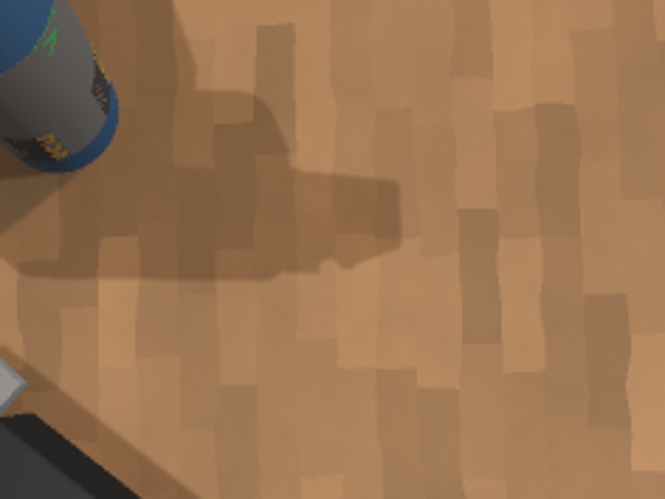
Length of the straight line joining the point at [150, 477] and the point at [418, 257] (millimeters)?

They're about 138 mm apart.

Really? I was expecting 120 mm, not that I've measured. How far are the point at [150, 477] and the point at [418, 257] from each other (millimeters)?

It's about 138 mm.

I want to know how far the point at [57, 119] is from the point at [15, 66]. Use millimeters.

Estimated: 38 mm.

